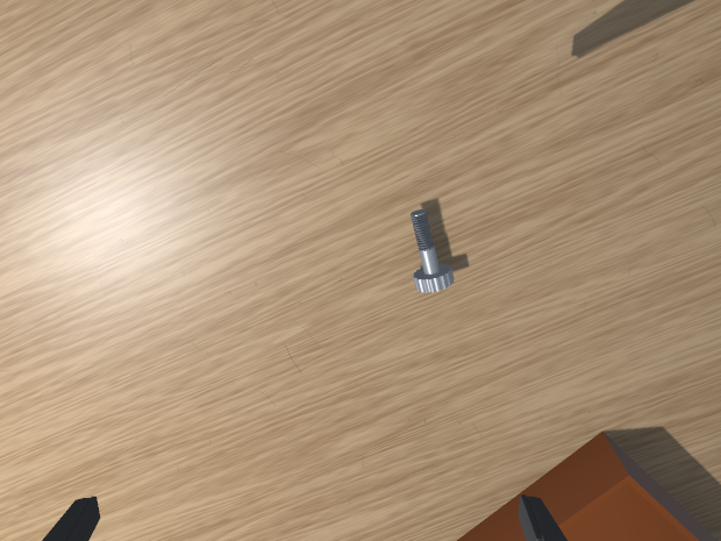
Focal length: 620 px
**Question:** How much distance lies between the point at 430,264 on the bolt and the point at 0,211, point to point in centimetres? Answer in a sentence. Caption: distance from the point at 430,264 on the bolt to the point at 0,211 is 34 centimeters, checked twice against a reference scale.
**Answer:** The direct distance between the point at 430,264 on the bolt and the point at 0,211 works out to 34cm.

